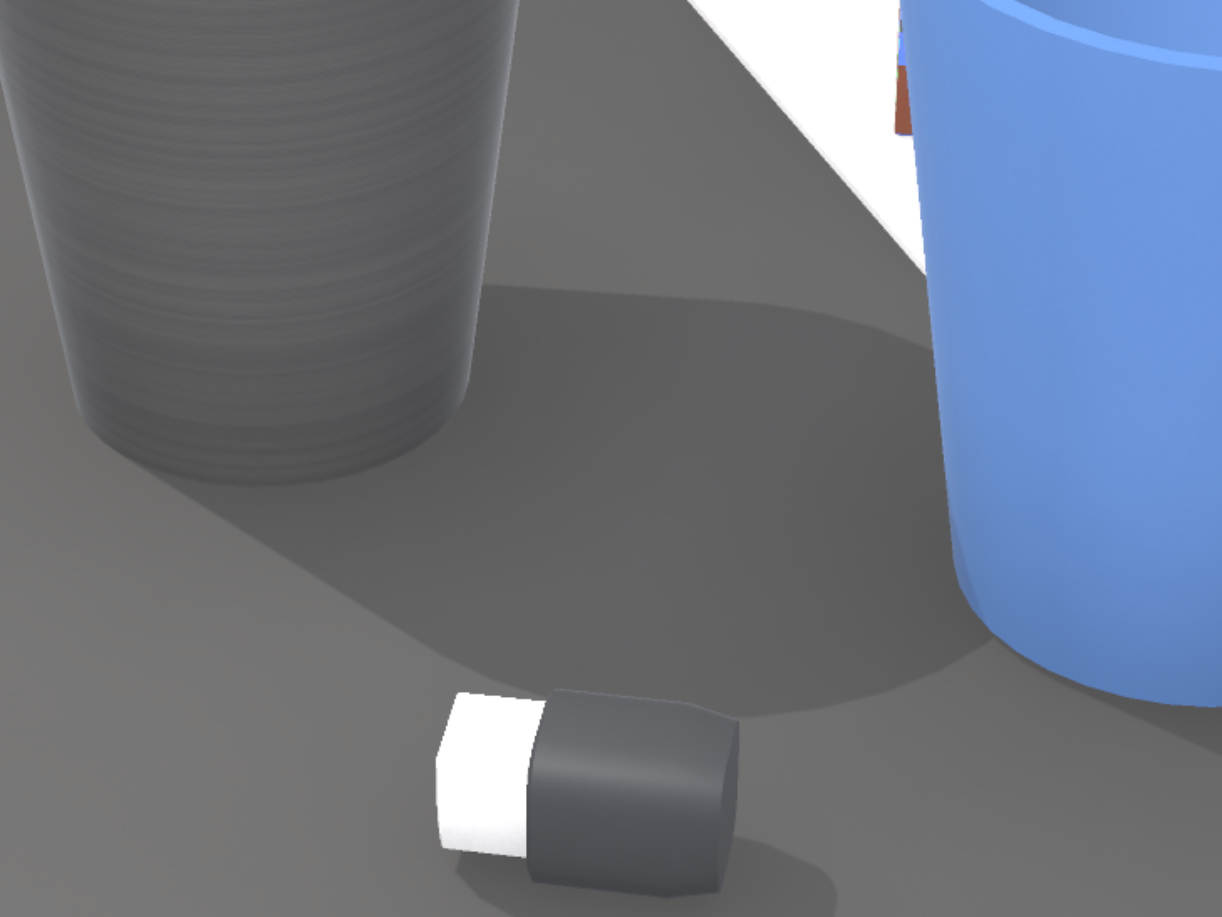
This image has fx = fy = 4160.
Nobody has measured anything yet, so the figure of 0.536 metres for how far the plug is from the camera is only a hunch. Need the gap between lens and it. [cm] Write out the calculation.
Physical size ≈ 2.3 cm
Endpoints: (575, 887), (596, 693)
Apparent size = √((596 − 575)² + (887 − 693)²) = 195 px
Distance = focal length × physical size / apparent size = 4160 × 2.3 / 195 = 49.1 cm
